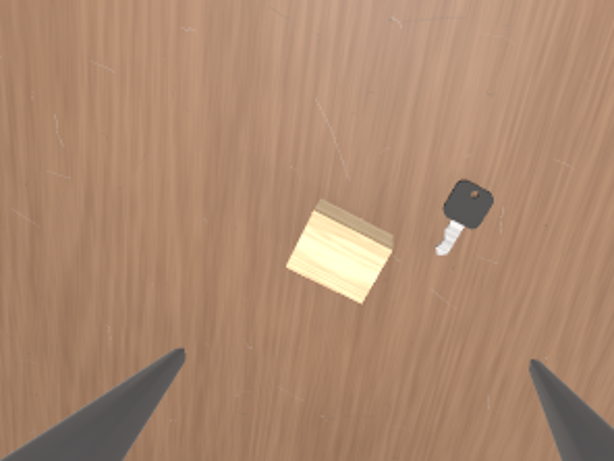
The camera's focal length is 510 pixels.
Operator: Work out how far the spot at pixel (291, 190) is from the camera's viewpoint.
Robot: 10.5 in or so.
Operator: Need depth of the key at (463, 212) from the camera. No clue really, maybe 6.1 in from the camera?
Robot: I'd say 9.8 in.
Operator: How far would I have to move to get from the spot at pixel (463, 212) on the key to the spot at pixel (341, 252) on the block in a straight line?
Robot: I'd say 2.6 in.
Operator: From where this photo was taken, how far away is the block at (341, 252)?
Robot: Its depth is about 9.8 in.
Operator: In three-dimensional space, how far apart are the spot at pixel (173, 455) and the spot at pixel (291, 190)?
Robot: They're about 7.8 in apart.
